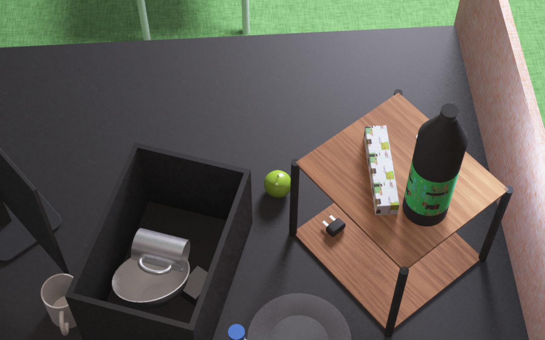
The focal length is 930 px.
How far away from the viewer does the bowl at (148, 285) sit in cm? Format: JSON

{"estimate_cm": 203}

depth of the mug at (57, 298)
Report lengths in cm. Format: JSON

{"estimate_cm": 203}

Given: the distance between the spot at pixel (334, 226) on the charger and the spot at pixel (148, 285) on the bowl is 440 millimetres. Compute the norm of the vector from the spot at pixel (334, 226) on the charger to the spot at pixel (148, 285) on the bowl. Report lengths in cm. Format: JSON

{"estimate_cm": 44}

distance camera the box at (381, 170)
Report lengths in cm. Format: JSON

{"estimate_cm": 186}

